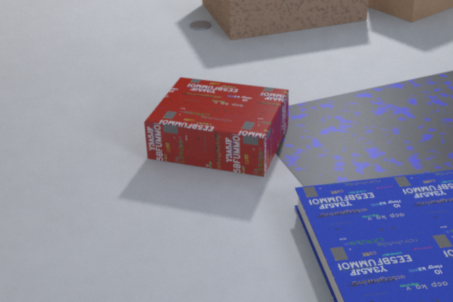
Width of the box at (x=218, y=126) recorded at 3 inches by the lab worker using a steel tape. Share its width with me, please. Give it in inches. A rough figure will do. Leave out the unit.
3
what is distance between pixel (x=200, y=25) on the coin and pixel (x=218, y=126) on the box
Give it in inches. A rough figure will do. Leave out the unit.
8
